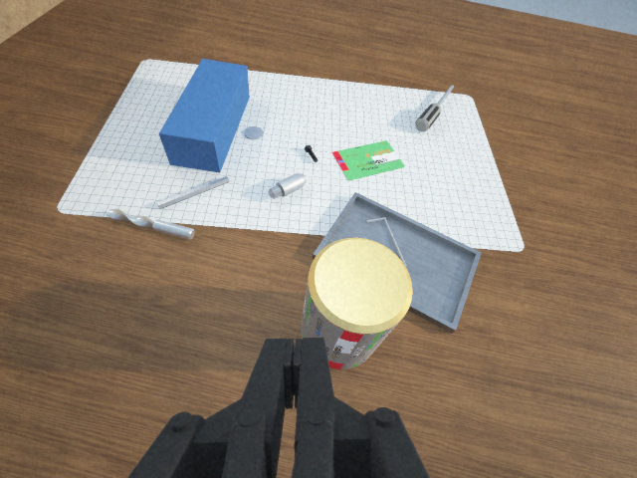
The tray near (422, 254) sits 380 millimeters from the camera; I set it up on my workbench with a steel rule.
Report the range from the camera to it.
380 millimeters
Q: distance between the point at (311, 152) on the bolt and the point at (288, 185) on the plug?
74 millimeters
